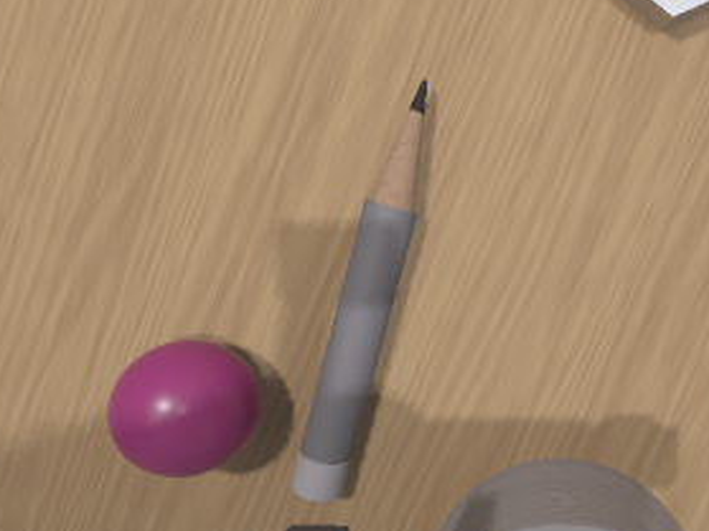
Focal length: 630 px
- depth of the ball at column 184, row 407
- ~19.9 cm
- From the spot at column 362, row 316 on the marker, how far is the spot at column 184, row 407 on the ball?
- ~5.6 cm
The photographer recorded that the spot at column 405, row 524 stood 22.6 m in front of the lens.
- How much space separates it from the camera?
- Roughly 22.6 cm. The 22.6 m figure must have the wrong number or unit.
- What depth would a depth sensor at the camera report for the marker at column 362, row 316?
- ~20.6 cm
